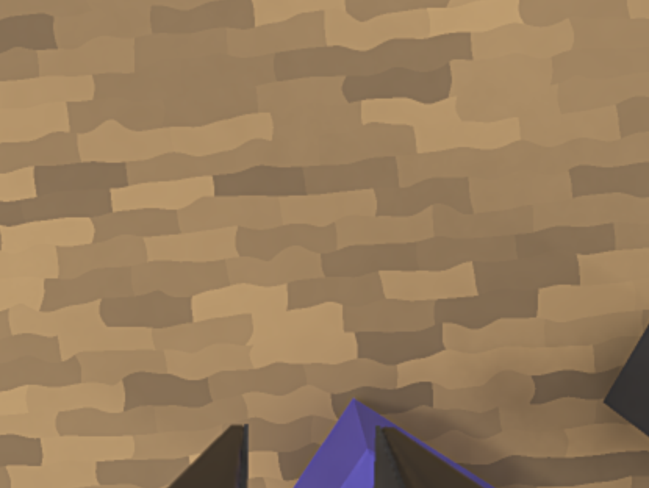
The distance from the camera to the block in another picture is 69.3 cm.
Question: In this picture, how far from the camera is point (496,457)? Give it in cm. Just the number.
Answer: 21.9

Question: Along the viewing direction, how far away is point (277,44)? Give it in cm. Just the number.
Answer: 19.8

